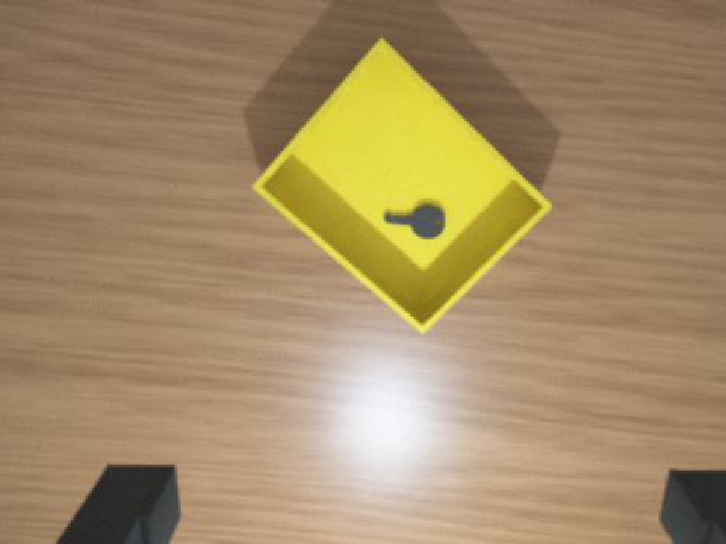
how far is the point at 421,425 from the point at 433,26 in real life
0.29 m.
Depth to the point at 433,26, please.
0.4 m.
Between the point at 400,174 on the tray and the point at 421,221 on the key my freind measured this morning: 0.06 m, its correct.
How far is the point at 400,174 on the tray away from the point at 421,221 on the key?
0.06 m.
